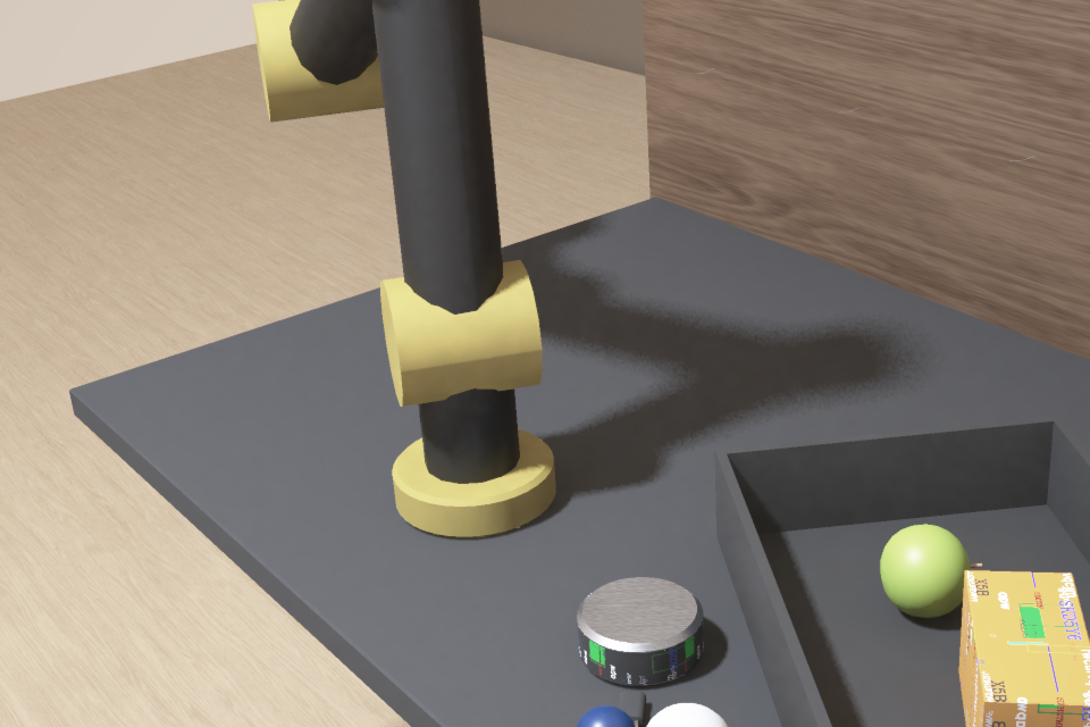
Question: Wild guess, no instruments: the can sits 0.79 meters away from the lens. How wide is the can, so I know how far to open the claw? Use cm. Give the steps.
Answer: Distance from the camera ≈ 105.9 cm
Opposite edges: (578, 632), (703, 632)
Apparent span = 703 - 578 = 125 px
Focal length ≈ 1600 px
Actual span = distance from the camera · apparent span / focal length = 105.9 · 125 / 1600 = 8.3 cm
